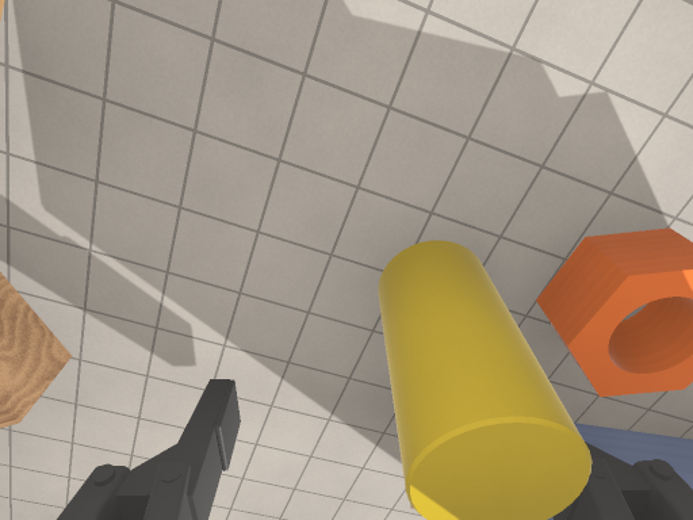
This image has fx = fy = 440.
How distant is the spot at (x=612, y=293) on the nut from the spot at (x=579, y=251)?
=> 1.8 centimetres
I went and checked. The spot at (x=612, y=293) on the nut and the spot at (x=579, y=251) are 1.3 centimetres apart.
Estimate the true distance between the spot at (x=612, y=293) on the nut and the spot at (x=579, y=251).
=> 1.3 centimetres
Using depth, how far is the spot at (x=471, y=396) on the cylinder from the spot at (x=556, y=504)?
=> 1.9 centimetres
